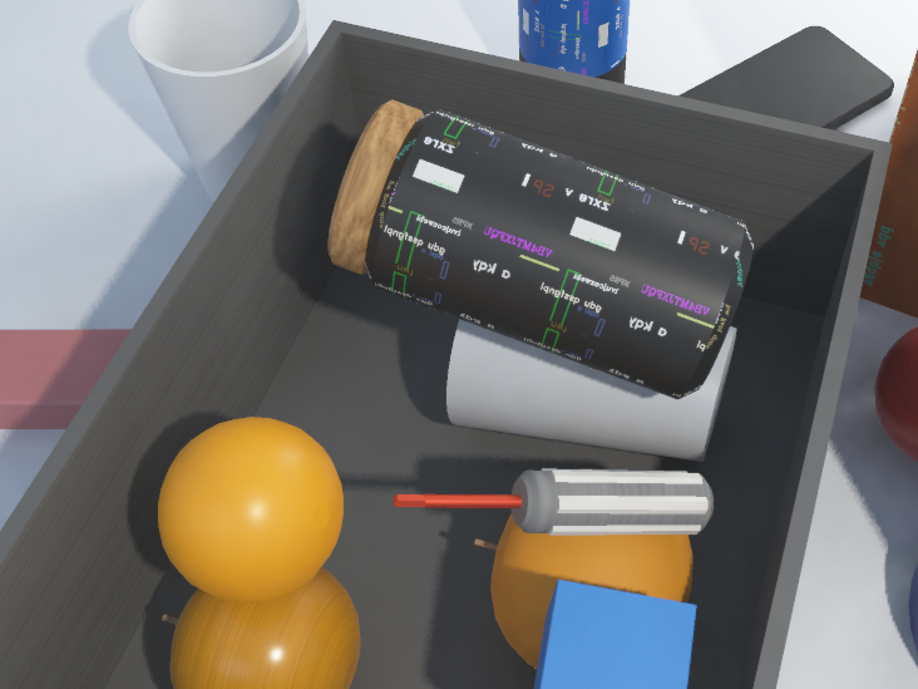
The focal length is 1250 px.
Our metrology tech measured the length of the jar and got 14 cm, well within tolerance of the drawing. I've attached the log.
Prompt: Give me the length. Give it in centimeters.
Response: 14

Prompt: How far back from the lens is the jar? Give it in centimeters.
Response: 41.9

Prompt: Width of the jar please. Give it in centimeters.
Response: 6.6

